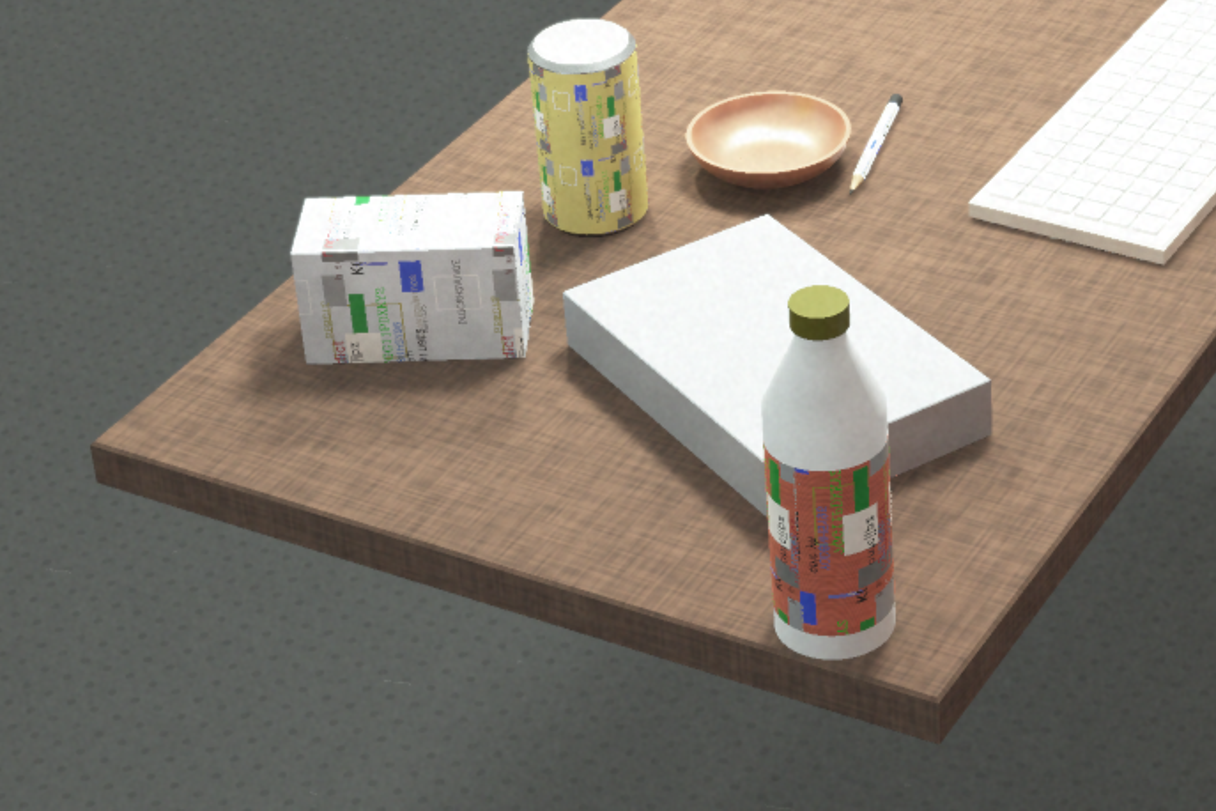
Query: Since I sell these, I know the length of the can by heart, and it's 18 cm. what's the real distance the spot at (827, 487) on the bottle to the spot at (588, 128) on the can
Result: approximately 59 cm
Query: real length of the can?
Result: 18 cm
